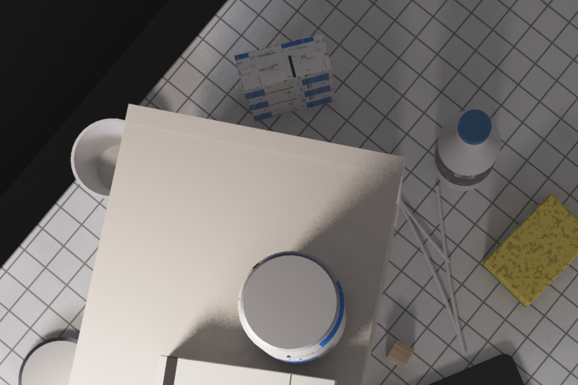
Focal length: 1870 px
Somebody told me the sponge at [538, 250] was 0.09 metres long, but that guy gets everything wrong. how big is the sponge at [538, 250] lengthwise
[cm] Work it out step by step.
Distance from the camera ≈ 187.4 cm
Opposite edges: (503, 285), (573, 214)
Size in the image = √((573 − 503)² + (285 − 214)²) = 100 px
Physical size = distance from the camera × size in the image ÷ focal length = 187.4 × 100 ÷ 1870 = 10.0 cm
